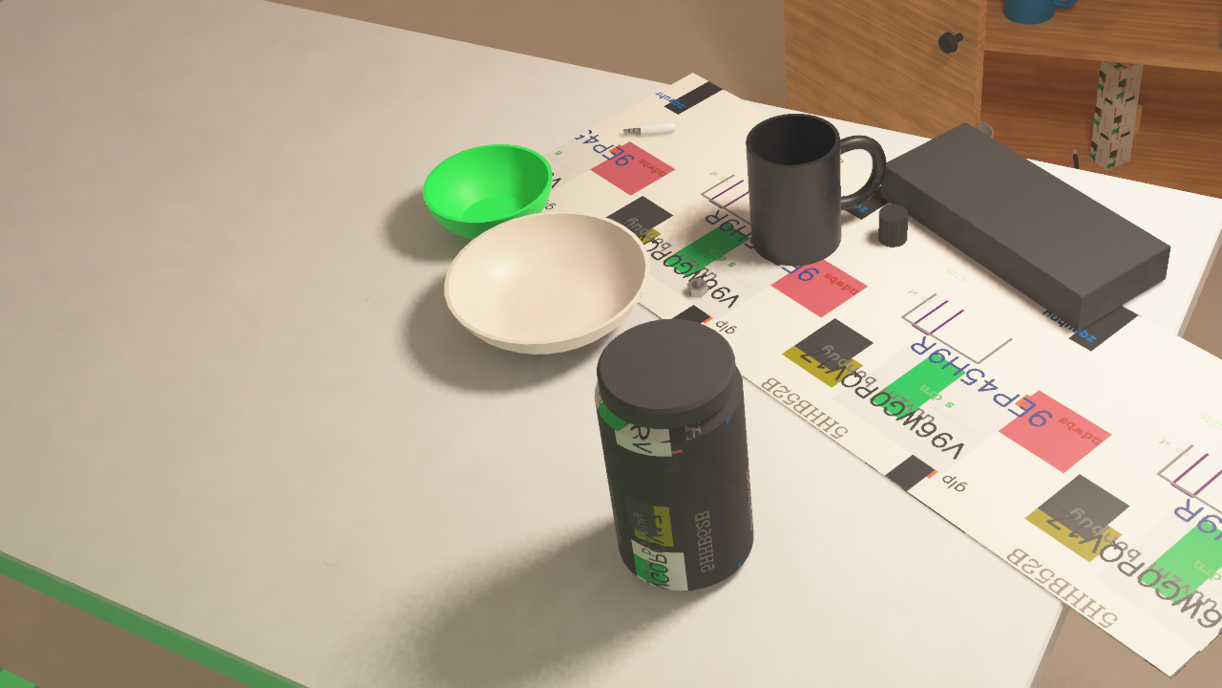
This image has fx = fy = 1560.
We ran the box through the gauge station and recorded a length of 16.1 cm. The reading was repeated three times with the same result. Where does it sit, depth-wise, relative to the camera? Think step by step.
True size = 16.1 cm (from the question)
Edge pixels: (904, 154), (1136, 295)
Size in the image = √((1136 − 904)² + (295 − 154)²) = 271 px
Depth = focal length × true size / size in the image = 1560 × 16.1 / 271 = 92.7 cm
